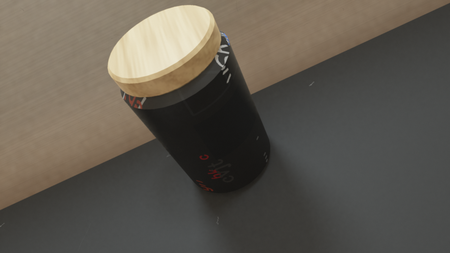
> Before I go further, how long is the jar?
approximately 143 millimetres
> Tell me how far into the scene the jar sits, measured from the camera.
approximately 174 millimetres
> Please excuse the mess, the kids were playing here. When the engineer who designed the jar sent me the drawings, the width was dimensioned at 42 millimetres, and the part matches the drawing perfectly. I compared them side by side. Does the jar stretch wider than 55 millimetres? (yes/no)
no
